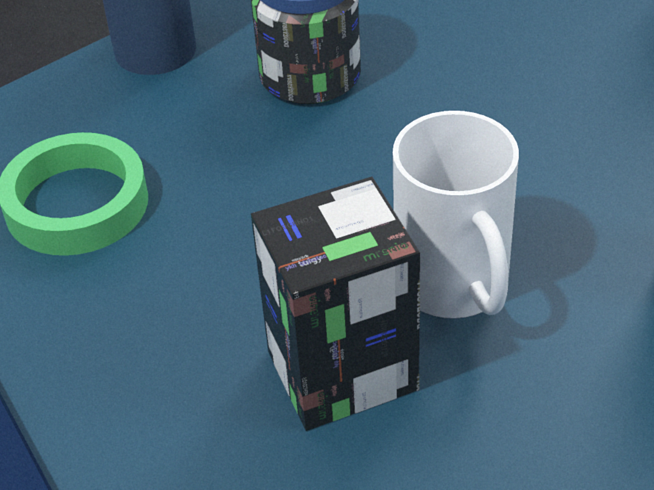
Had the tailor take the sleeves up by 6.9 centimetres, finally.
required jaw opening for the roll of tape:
9.7 centimetres
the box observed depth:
67.8 centimetres
